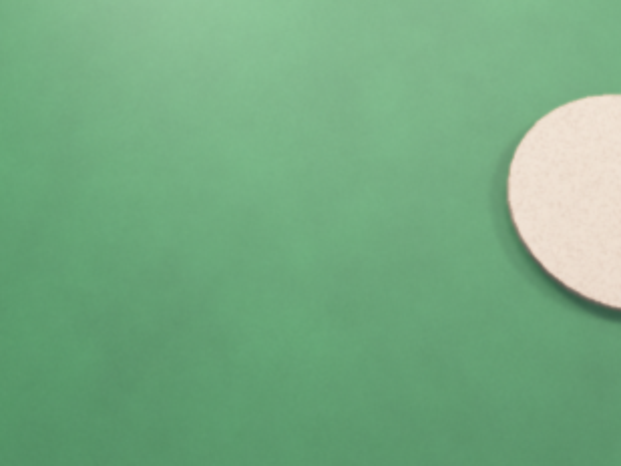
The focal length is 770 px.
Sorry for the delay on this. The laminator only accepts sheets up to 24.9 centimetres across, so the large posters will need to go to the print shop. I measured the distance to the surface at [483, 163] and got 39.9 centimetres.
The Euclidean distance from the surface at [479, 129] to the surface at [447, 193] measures 4.2 centimetres.
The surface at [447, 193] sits 39.3 centimetres from the camera.
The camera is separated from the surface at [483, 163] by 39.9 centimetres.
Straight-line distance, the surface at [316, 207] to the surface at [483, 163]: 9 centimetres.
